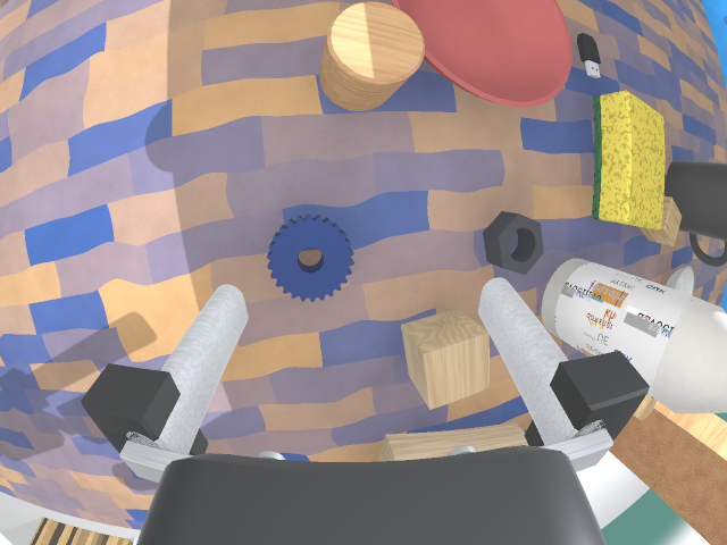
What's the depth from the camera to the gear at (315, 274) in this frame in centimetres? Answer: 14.8 centimeters.
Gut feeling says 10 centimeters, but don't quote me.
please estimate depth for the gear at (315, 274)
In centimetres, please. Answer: 14.8 centimeters.
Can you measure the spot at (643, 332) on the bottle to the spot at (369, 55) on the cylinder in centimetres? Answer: 18.1 centimeters.
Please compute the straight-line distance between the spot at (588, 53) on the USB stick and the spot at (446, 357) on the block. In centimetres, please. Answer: 23.6 centimeters.
